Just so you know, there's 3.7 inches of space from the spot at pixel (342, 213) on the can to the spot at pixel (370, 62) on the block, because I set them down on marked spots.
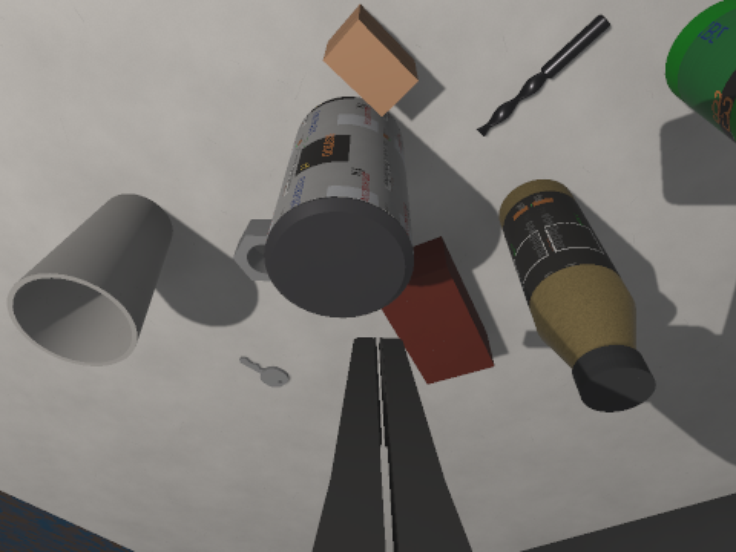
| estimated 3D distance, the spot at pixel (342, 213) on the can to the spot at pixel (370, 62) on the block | 3.7 inches. |
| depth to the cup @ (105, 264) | 10.8 inches. |
